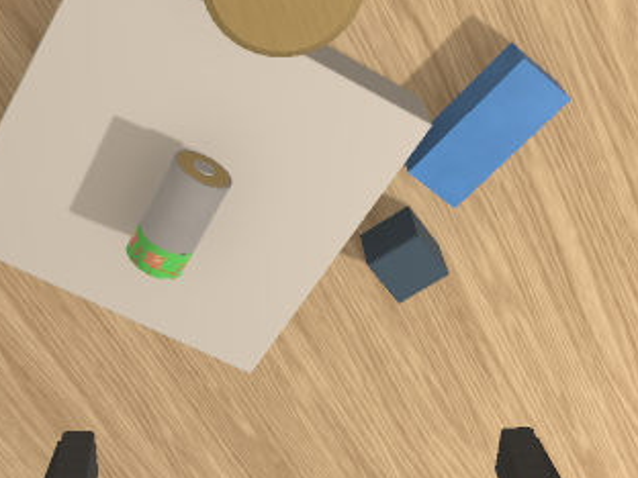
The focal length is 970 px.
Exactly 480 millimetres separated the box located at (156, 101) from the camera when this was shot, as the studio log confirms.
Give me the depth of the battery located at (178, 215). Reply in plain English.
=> That's 478 millimetres.
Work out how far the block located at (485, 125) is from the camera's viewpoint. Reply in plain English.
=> The depth is 518 millimetres.
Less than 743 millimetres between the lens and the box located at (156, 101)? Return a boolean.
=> true
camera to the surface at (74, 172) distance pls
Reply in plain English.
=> It's 497 millimetres away.
